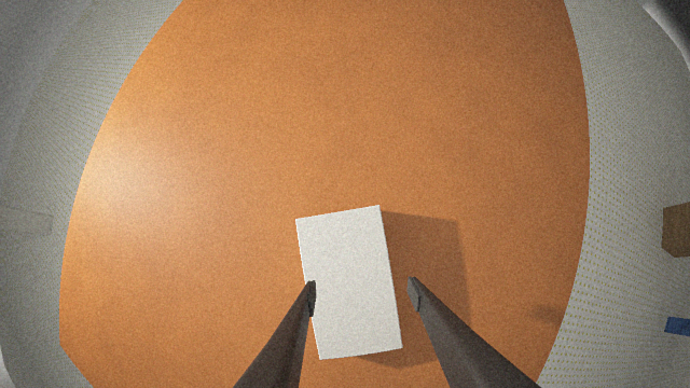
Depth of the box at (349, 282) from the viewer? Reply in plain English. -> Close to 0.189 meters.
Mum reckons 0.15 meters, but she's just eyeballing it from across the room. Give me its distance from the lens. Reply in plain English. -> I'd say 0.189 meters.
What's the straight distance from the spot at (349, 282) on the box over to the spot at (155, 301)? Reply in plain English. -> They're about 0.225 meters apart.
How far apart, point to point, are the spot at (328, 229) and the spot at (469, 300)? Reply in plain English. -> Around 0.147 meters, point to point.
